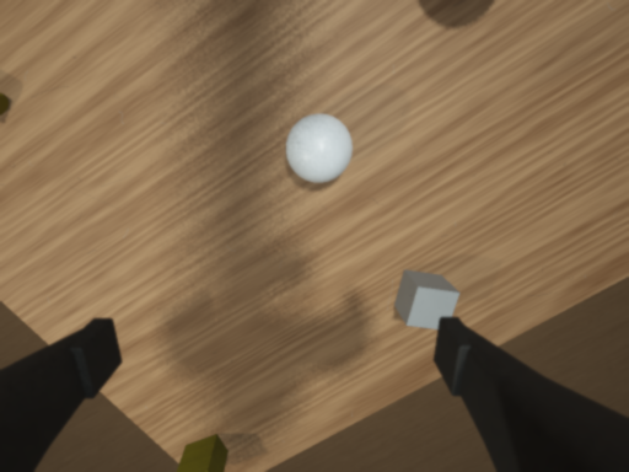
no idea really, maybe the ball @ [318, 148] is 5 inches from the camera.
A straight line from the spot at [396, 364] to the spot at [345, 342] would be 2.1 inches long.
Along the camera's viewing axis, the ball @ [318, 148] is 7.5 inches out.
